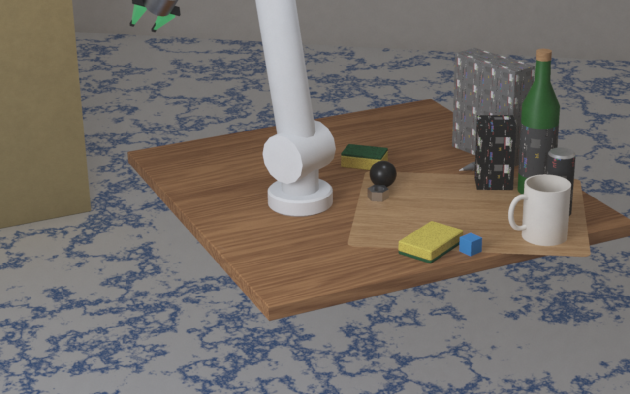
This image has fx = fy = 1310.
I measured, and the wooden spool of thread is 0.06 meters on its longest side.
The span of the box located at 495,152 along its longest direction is 0.15 meters.
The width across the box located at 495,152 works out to 0.08 meters.
